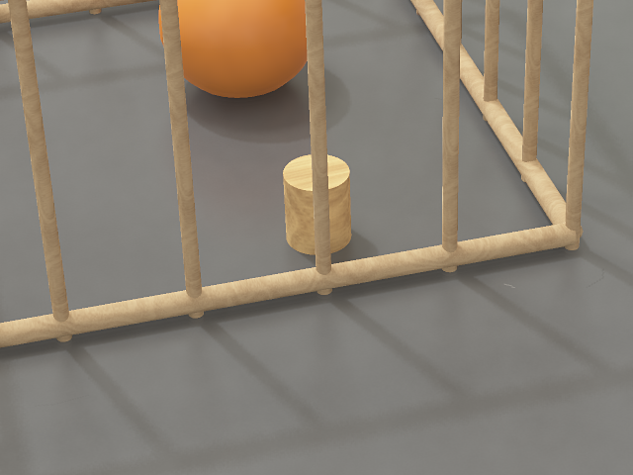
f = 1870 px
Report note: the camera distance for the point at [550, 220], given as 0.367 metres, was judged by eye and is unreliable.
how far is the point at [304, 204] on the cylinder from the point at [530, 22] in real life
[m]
Approx. 0.116 metres.
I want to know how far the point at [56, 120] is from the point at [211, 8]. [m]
Approx. 0.091 metres.
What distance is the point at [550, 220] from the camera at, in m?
Approx. 0.758 metres.
